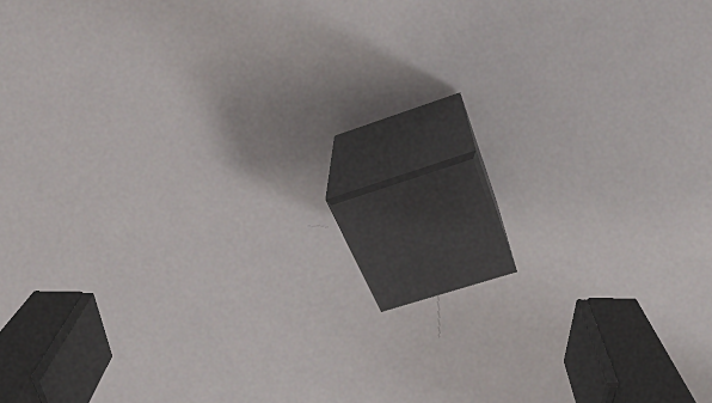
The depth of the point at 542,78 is 160 millimeters.
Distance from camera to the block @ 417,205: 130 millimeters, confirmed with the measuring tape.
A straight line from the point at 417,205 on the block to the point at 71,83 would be 86 millimeters long.
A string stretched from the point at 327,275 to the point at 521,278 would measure 54 millimeters.
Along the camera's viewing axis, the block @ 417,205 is 130 millimeters out.
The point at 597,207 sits 166 millimeters from the camera.
